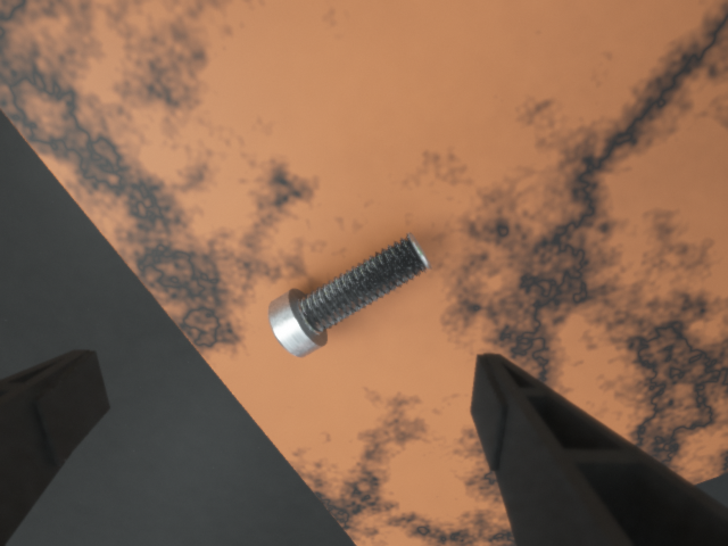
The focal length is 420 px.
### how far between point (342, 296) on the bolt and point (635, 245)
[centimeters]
14.2

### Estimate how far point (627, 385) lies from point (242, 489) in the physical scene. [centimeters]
127.7

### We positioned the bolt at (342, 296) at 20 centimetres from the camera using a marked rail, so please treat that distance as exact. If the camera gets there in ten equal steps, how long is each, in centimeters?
2

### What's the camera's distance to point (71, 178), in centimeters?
20.6

